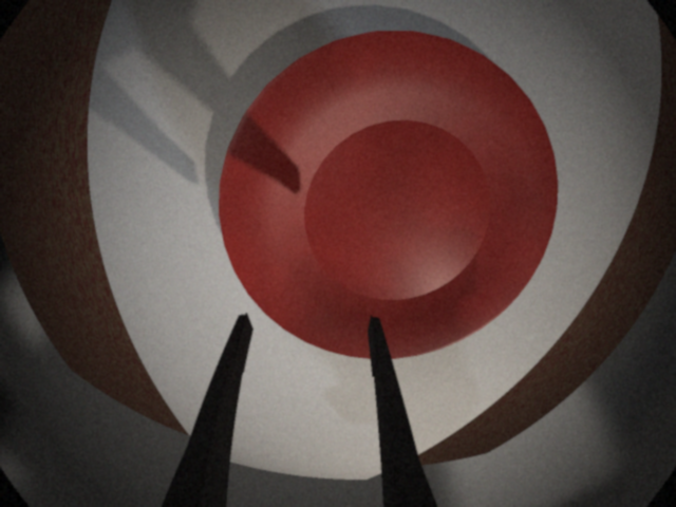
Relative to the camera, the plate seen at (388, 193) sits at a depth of 140 mm.
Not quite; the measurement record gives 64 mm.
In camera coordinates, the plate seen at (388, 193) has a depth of 64 mm.
